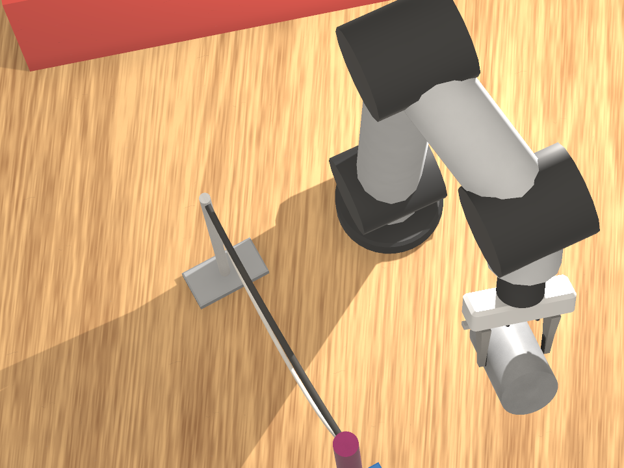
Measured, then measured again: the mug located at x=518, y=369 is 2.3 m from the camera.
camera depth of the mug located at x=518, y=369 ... 2.3 m.
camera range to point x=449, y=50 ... 2.1 m.
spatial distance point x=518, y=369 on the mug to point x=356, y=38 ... 0.4 m.
